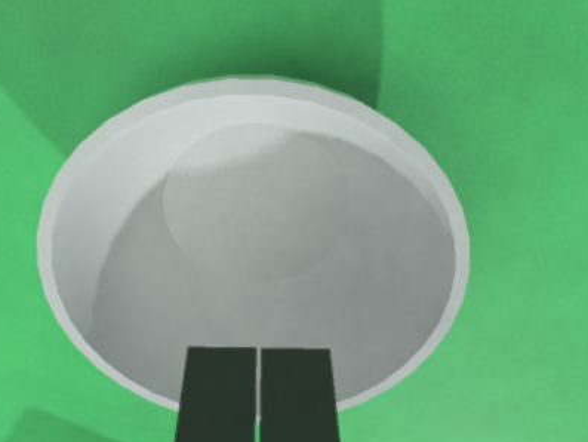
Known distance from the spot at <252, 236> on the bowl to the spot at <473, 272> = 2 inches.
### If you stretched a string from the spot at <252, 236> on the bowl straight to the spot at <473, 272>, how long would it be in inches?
2 inches

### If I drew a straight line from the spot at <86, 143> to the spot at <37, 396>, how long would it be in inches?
3.9 inches

